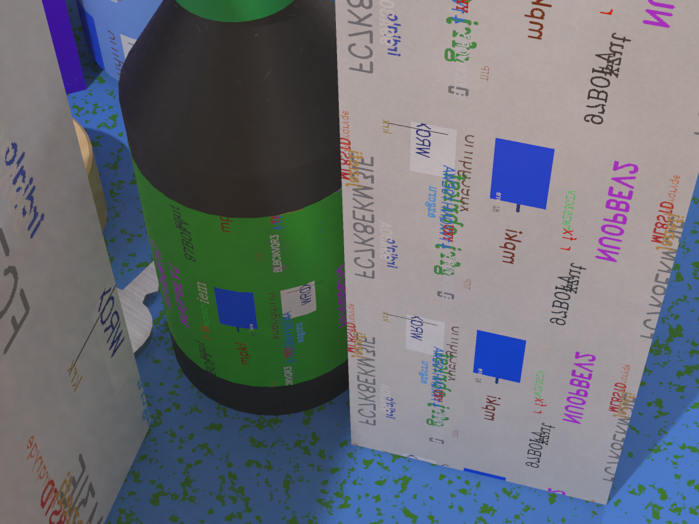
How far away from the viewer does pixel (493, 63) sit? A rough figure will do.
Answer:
0.25 m
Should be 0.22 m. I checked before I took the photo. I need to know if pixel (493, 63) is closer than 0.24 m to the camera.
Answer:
yep
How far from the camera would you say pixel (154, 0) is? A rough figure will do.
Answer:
0.37 m
